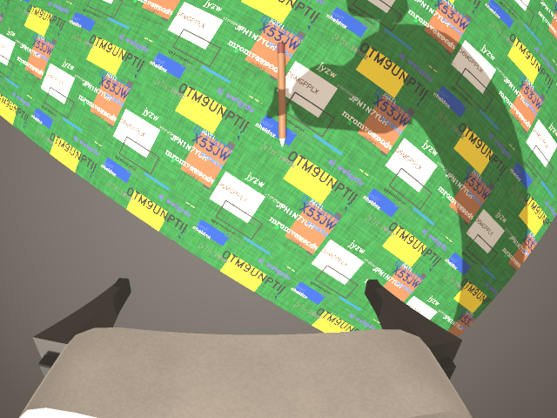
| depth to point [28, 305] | 1400 mm |
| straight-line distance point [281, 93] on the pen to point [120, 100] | 213 mm |
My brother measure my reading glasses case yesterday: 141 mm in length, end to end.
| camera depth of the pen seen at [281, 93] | 355 mm |
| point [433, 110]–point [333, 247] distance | 220 mm |
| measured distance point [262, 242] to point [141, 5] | 357 mm |
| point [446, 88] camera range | 347 mm |
